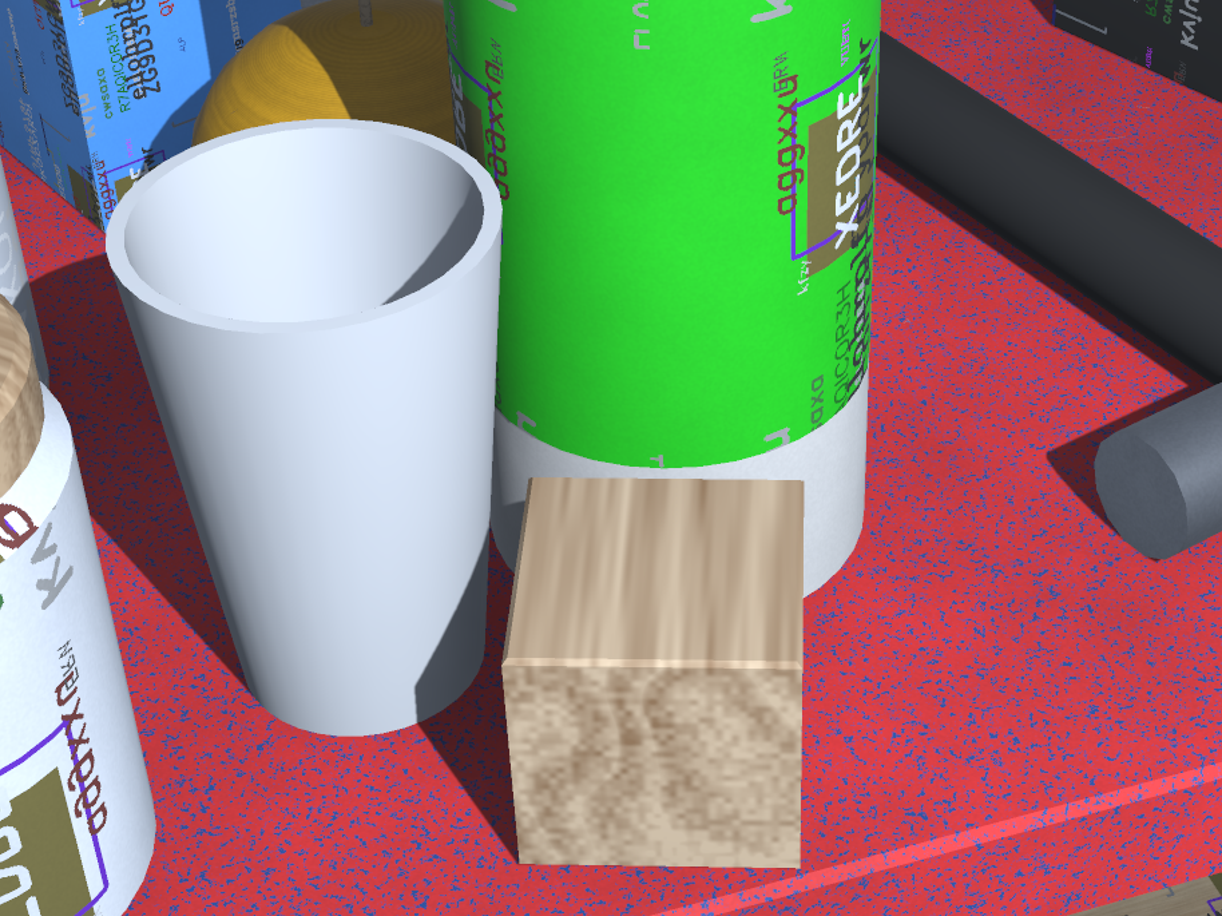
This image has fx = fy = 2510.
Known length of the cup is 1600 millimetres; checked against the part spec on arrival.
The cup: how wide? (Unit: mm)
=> The cup: about 57 millimetres.
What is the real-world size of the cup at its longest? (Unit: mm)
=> Roughly 109 millimetres. The 1600 millimetres figure must have the wrong number or unit.
